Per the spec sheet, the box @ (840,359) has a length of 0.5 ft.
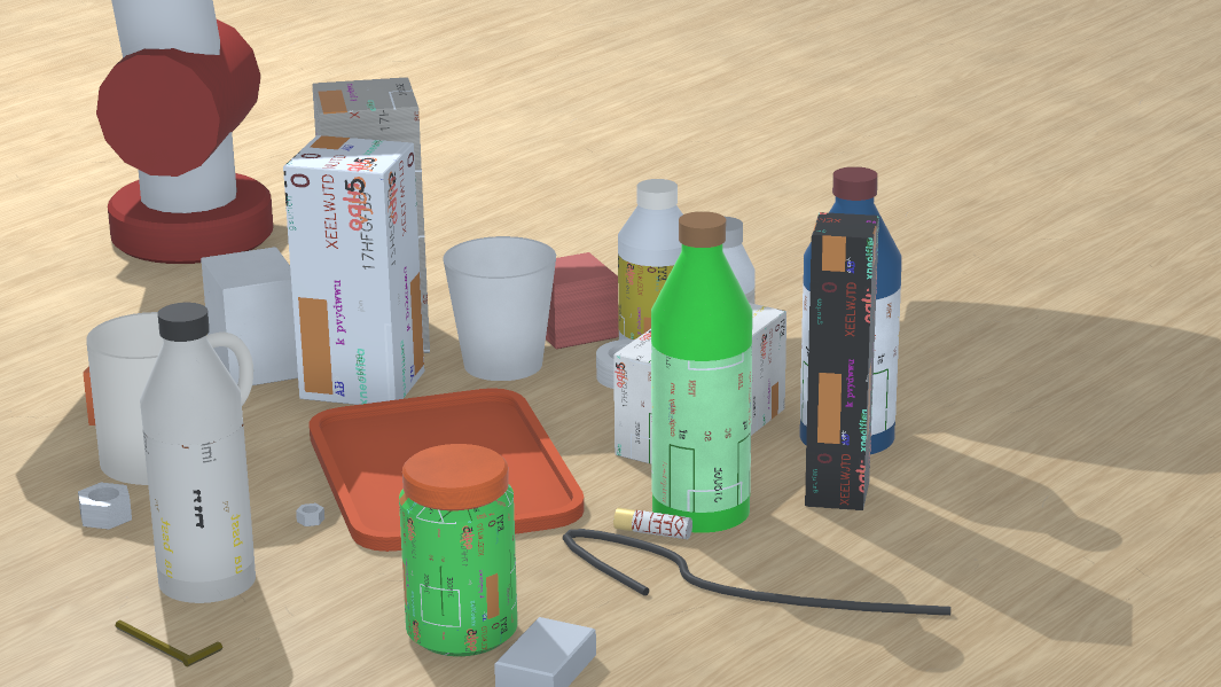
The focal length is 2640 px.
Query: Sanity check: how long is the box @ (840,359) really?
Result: 0.5 ft
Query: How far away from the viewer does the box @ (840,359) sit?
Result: 4.3 ft
